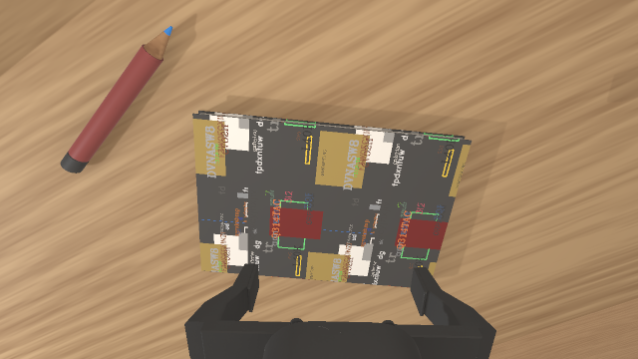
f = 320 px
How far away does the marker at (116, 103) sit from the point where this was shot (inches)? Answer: 8.4 inches
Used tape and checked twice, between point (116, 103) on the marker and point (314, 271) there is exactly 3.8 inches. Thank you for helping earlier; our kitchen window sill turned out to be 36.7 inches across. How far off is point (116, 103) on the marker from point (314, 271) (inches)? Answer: 3.8 inches
